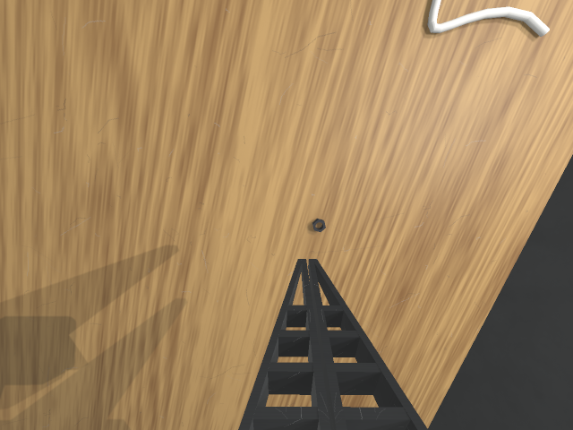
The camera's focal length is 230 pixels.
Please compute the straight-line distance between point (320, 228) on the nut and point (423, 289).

Approximately 11.7 cm

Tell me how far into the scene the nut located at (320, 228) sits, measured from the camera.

Approximately 19.1 cm

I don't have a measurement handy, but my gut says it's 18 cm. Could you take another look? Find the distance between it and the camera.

Approximately 19.1 cm

